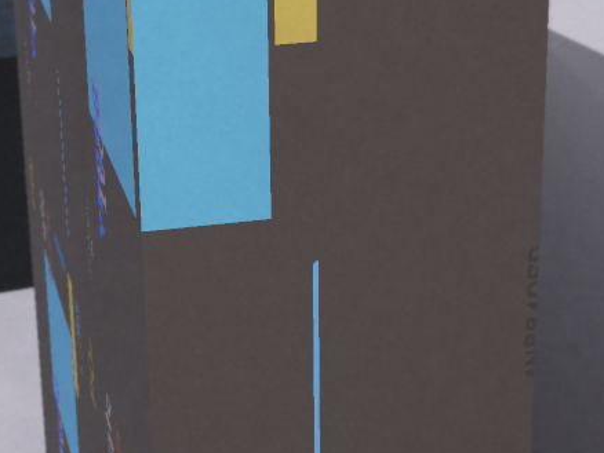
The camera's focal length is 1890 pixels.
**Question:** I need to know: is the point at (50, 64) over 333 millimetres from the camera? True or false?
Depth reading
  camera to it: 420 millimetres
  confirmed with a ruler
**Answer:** True.

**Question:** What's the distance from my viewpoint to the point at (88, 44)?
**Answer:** That's 344 millimetres.

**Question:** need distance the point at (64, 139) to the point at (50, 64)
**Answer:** I get 22 millimetres.

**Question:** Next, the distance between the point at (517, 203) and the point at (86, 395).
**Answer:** Straight line: 139 millimetres.

